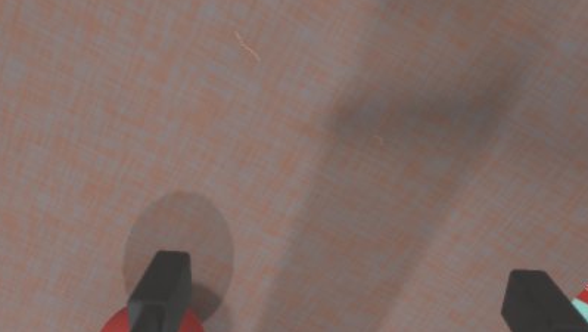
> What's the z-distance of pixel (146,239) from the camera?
About 266 millimetres.
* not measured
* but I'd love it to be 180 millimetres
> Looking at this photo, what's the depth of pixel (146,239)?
About 266 millimetres.
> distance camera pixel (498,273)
About 270 millimetres.
